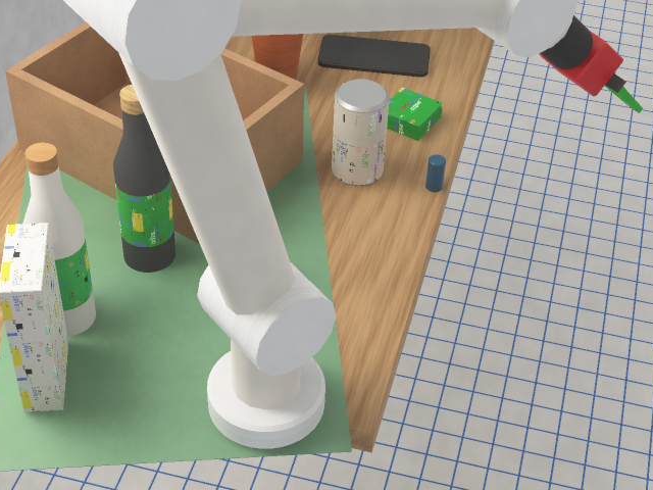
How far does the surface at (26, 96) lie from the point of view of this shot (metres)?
About 1.46 meters.

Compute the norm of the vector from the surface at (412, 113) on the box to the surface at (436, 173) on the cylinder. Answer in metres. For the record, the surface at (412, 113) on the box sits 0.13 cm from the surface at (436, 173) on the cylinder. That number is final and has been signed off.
0.13 cm can't be right. It looks like about 0.133 meters.

